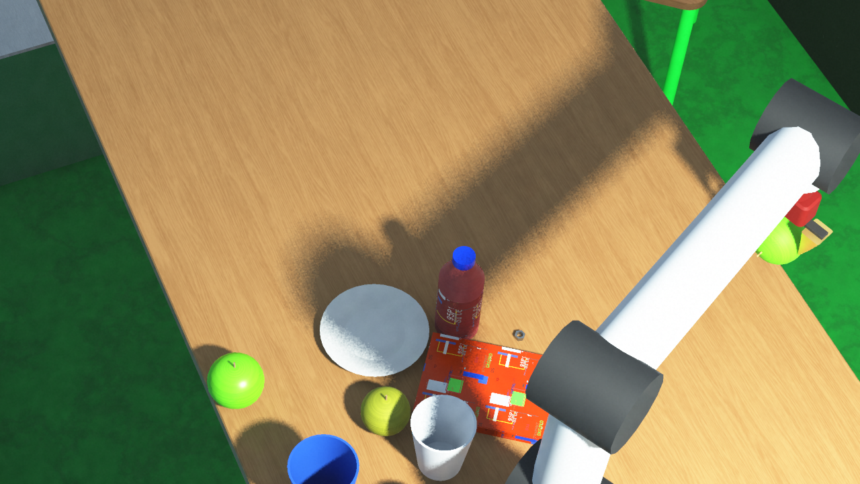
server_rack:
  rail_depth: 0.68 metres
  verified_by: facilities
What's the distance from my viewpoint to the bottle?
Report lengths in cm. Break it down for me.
True size: about 6.0 cm
Endpoints: (437, 289), (482, 294)
Size in the image = sqrt((482 - 437)^2 + (294 - 289)^2) = 45 px
Focal length: about 1730 px
Depth = focal length * true size / size in the image = 1730 * 6.0 / 45 = 230.7 cm
